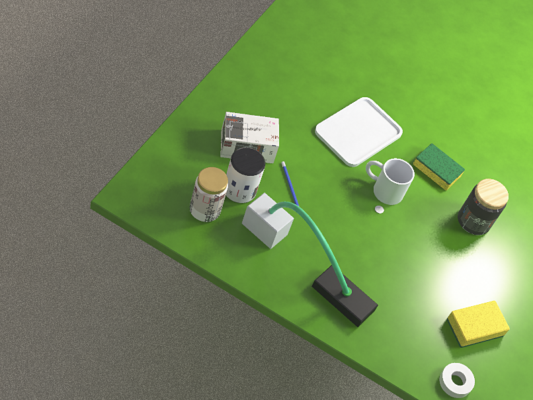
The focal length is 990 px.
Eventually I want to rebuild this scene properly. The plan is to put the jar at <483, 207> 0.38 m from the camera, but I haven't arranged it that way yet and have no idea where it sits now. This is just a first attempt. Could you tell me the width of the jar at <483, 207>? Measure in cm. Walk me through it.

Depth: about 218.5 cm
Edges: (468, 197), (498, 216)
Size in pixels = sqrt((498 - 468)^2 + (216 - 197)^2) = 36 px
True size = depth * size in pixels / focal length = 218.5 * 36 / 990 = 7.9 cm
